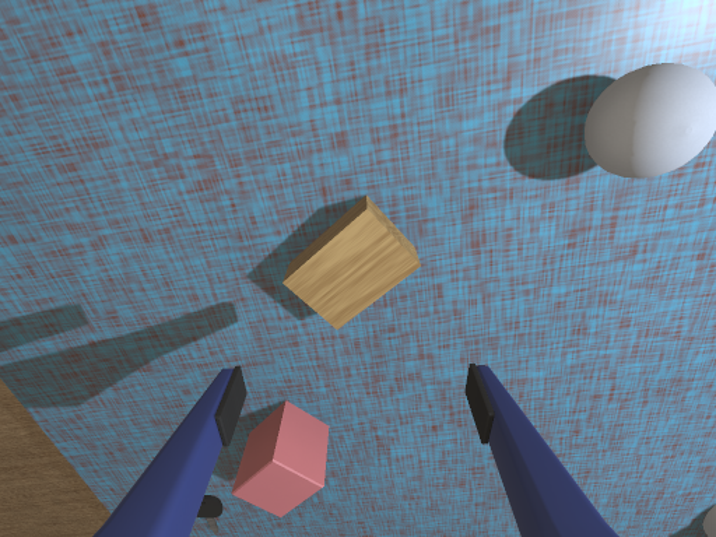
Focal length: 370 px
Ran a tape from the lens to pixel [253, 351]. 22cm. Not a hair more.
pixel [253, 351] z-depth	22cm.
